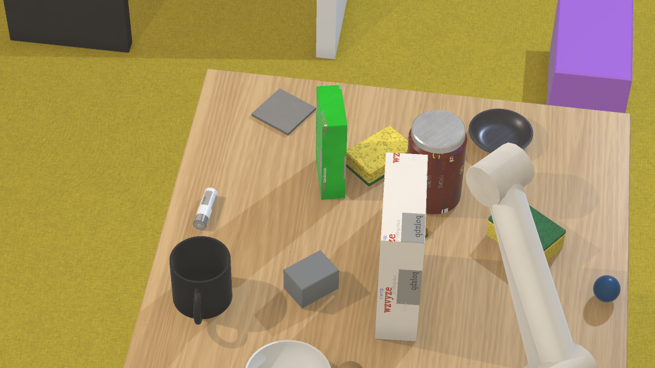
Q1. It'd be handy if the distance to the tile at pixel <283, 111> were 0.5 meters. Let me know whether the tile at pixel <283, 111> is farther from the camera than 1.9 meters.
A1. yep

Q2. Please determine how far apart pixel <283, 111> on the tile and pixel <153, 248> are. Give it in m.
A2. 1.1 meters

